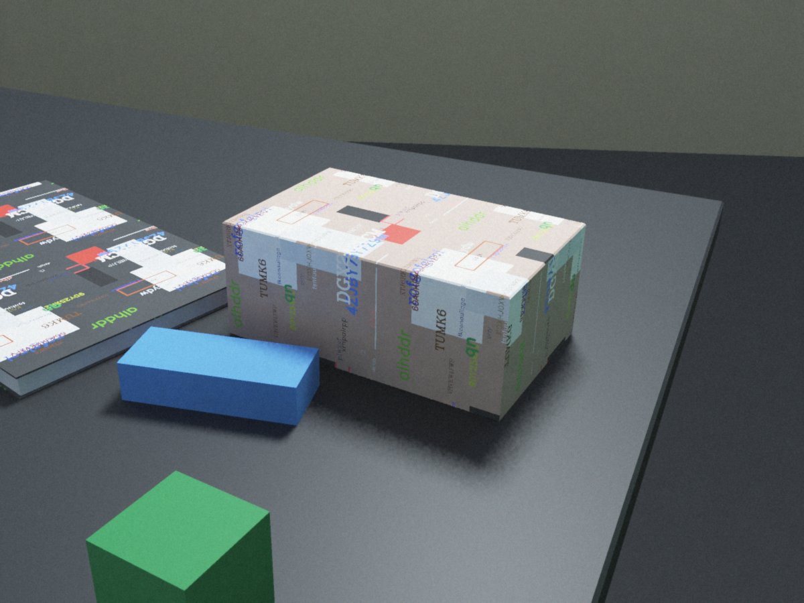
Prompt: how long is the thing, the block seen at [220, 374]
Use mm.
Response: About 94 mm

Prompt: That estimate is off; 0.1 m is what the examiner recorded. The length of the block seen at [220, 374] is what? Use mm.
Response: 100 mm

